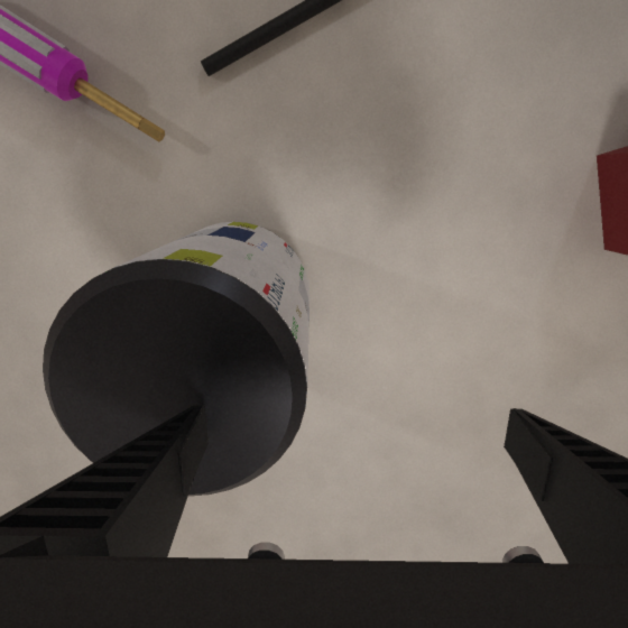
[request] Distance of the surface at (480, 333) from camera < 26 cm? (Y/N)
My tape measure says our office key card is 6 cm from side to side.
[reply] Y.
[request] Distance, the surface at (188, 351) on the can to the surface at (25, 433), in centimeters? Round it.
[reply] 20 cm.
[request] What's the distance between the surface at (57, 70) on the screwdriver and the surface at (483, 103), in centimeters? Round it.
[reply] 18 cm.
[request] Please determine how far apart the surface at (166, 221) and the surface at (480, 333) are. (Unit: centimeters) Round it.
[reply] 17 cm.
